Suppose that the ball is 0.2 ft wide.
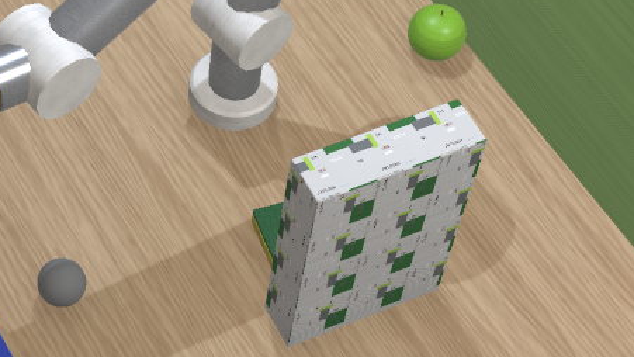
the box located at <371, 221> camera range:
6.7 ft
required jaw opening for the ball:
0.2 ft
